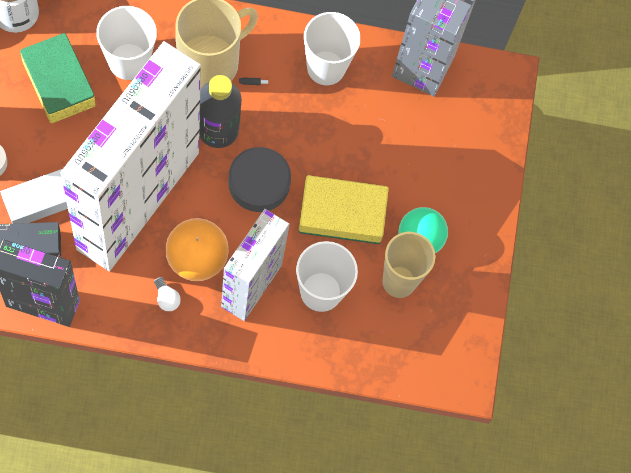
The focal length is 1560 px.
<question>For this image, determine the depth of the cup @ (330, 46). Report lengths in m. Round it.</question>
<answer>2.2 m.</answer>
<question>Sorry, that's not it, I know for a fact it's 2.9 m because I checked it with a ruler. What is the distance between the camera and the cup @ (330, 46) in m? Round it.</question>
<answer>2.9 m.</answer>
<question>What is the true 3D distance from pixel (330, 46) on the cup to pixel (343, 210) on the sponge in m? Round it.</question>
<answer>0.3 m.</answer>
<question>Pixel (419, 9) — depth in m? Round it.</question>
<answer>2.7 m.</answer>
